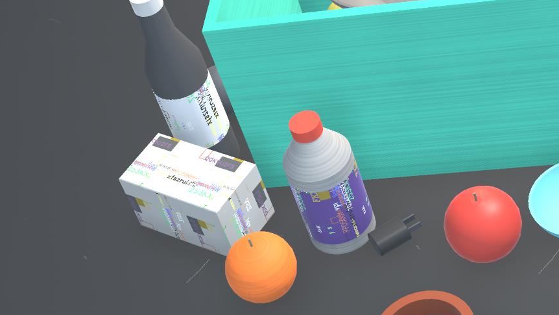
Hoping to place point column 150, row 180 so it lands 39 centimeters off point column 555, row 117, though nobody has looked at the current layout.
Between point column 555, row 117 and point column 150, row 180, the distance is 41 centimeters.
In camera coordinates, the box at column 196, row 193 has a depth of 160 centimeters.
